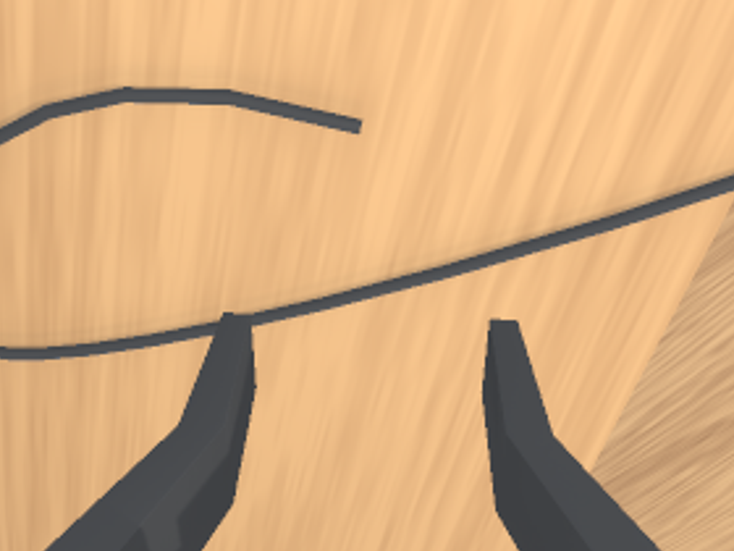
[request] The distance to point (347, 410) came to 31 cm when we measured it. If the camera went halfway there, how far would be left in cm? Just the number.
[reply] 15.5
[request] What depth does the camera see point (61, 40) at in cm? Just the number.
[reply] 23.2
